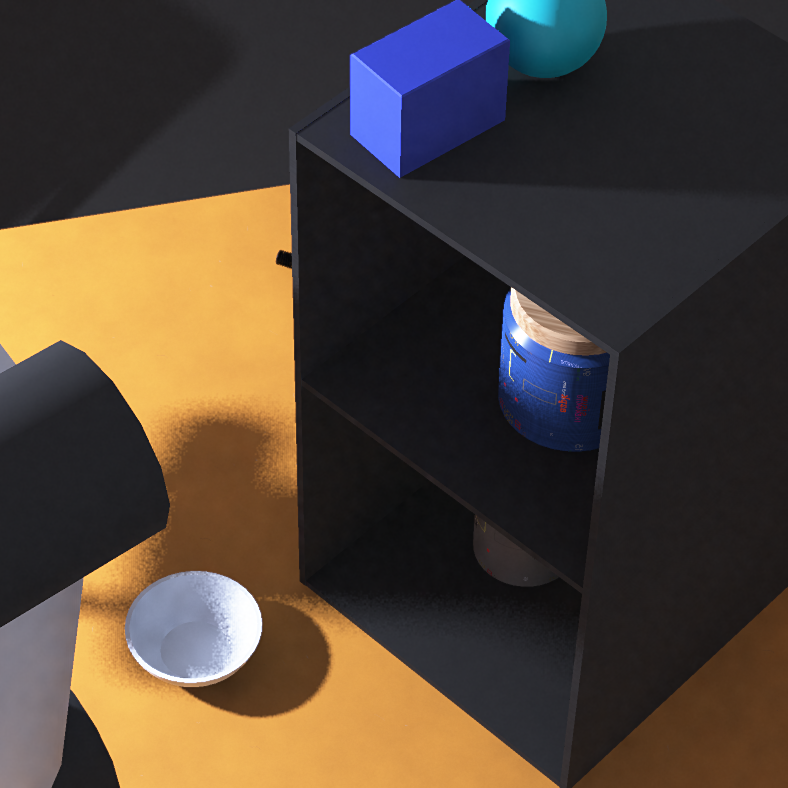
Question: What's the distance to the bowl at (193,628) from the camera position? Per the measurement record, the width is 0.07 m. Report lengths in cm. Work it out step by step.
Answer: Actual size = 7.0 cm, as given
Opposite edges: (125, 629), (261, 629)
Size in pixels = 261 - 125 = 136 px
Focal length ≈ 2530 px
Distance from the camera = focal length * actual size / size in pixels = 2530 * 7.0 / 136 = 130.2 cm
